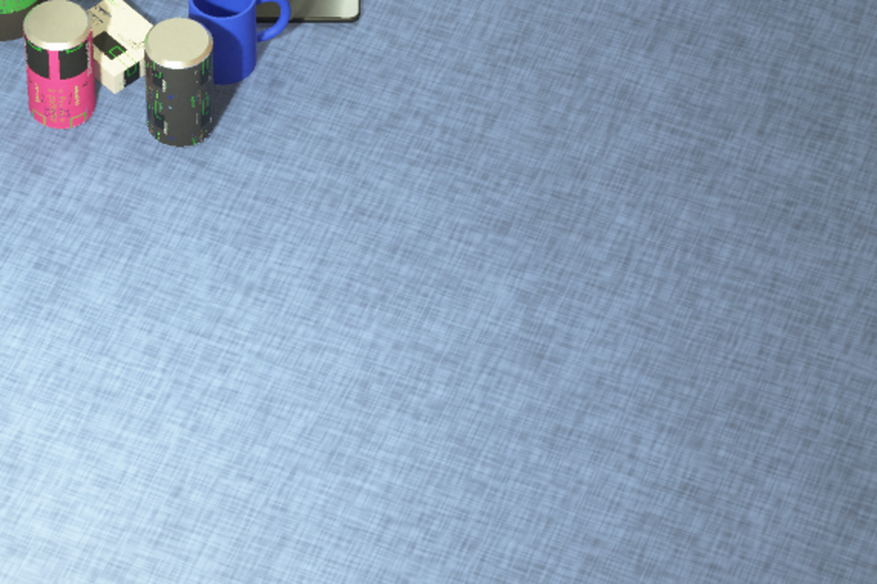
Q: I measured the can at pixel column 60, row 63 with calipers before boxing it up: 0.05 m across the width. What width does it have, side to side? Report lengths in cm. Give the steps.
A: Real span ≈ 5.0 cm (as stated)
There's nothing to calculate: the width is 5.0 cm.
